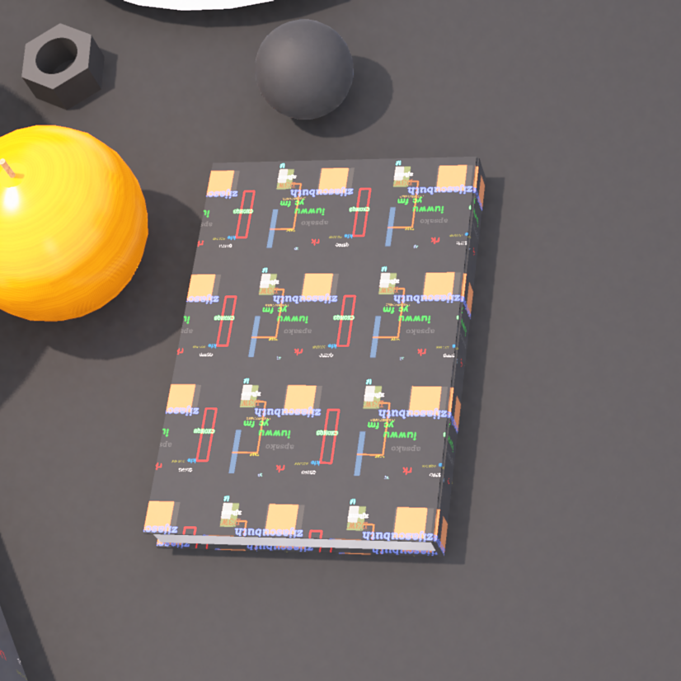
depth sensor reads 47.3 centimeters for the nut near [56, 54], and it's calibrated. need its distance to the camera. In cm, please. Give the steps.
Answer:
Depth = 47.3 cm (given)
So the depth is 47.3 cm.
